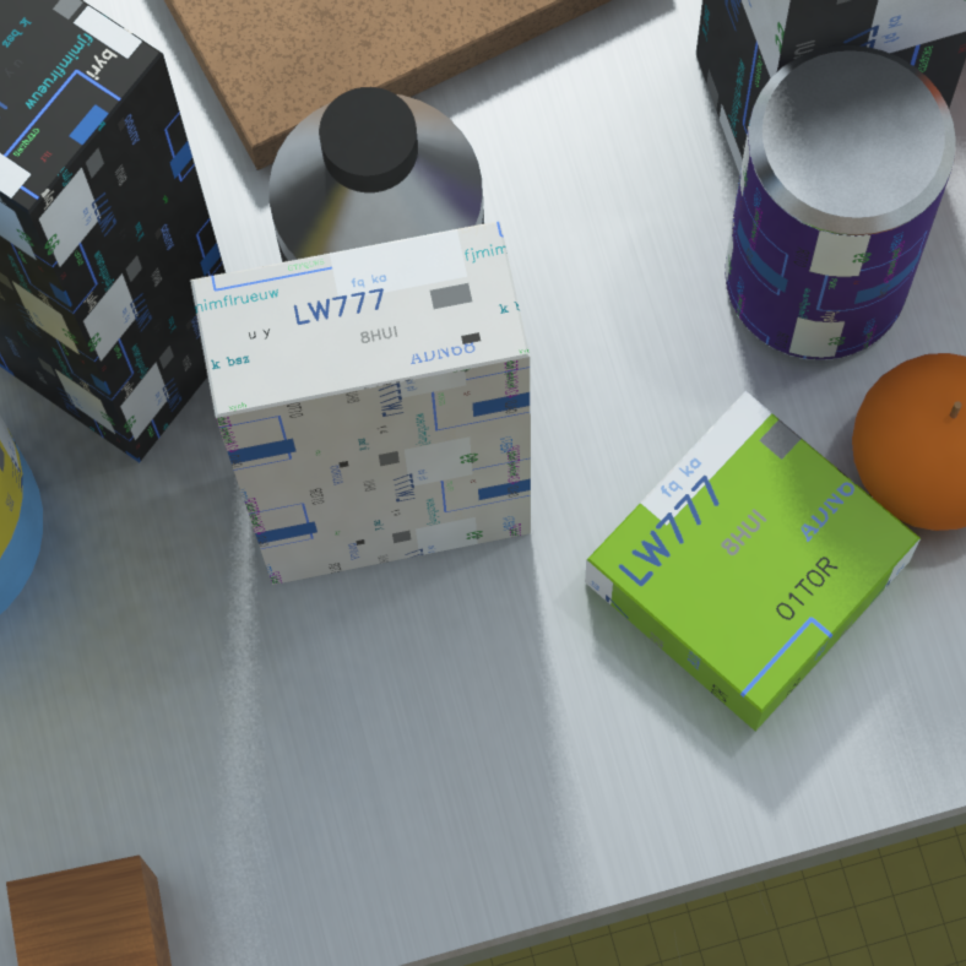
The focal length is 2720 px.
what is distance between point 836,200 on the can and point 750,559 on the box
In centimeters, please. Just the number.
13.1
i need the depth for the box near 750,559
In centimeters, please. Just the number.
91.6
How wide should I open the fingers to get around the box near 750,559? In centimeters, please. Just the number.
8
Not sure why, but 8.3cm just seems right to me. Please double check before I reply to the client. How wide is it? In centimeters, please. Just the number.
8
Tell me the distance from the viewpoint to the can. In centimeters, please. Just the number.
85.7
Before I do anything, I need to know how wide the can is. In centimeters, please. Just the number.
6.3
